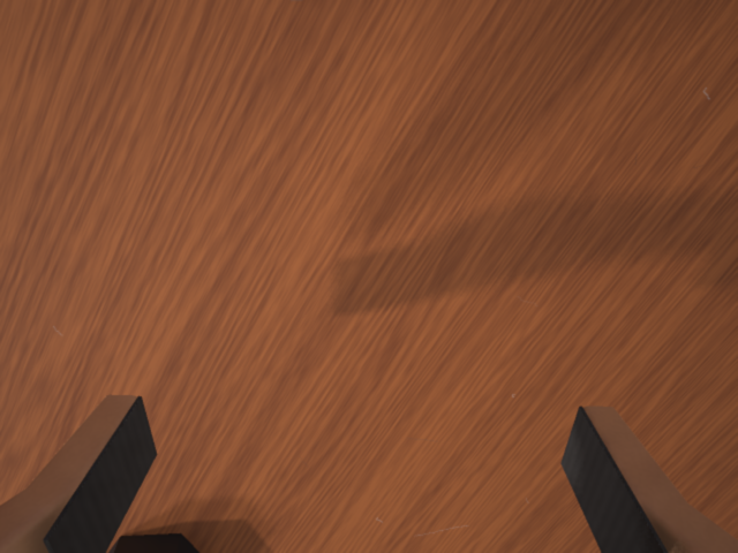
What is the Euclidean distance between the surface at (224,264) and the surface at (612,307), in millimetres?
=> A string stretched from the surface at (224,264) to the surface at (612,307) would measure 137 millimetres.
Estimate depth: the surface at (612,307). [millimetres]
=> The range from the camera to the surface at (612,307) is 164 millimetres.
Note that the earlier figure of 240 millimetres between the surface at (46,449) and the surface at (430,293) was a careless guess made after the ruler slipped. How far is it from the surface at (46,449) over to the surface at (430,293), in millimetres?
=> From the surface at (46,449) to the surface at (430,293) it is 141 millimetres.
